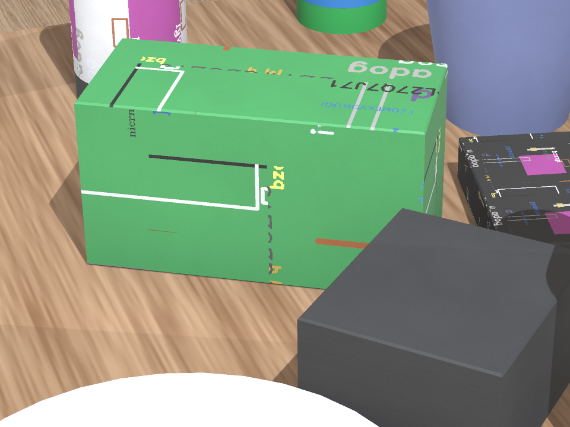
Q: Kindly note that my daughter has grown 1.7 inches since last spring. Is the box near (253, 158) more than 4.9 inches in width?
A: No
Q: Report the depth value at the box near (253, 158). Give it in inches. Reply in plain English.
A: That's 26.4 inches.
